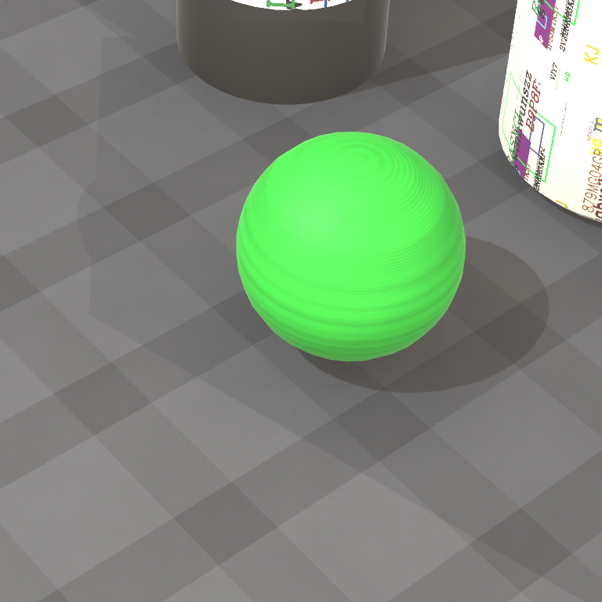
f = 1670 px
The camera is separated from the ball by 452 mm.
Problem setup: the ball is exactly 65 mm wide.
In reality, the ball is 65 mm wide.
